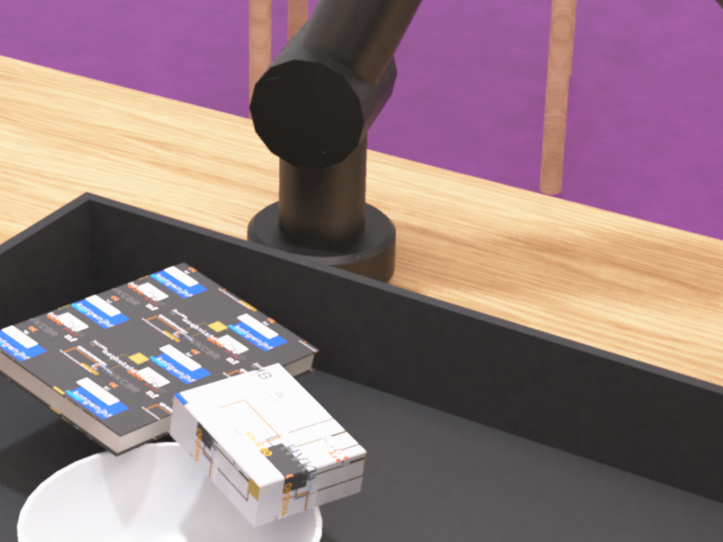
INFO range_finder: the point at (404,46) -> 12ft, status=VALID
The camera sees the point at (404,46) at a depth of 12ft.
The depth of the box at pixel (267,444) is 4.5ft.
